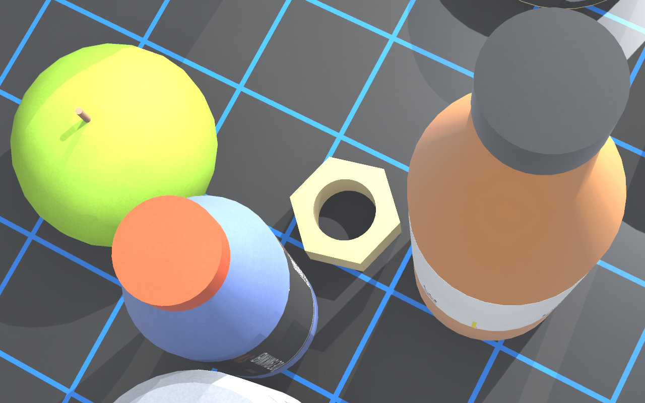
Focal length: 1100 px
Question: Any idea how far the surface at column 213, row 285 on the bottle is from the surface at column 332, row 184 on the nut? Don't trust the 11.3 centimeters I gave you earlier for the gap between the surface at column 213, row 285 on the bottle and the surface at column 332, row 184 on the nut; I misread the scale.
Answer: 14.5 centimeters

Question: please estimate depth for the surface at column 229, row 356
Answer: 34.2 centimeters

